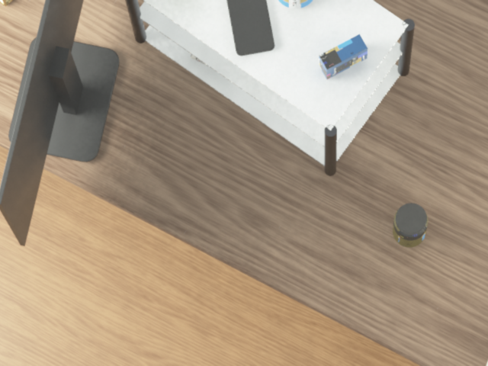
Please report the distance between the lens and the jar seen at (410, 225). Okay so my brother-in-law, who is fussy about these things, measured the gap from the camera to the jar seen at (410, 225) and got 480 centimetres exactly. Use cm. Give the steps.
Distance = 480.0 cm (as stated)
Answer: 480.0 cm
